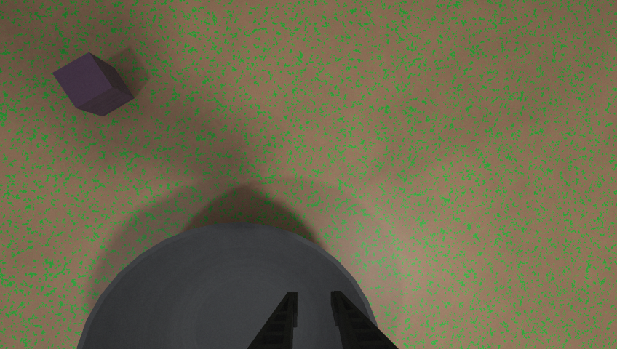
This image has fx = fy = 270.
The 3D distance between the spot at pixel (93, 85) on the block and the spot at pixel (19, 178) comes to 9.8 cm.
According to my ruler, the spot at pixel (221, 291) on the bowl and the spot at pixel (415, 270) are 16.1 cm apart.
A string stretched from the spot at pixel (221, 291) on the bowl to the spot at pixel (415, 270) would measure 16.1 cm.
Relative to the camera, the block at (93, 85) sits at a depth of 18.3 cm.
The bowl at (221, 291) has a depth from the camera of 21.3 cm.
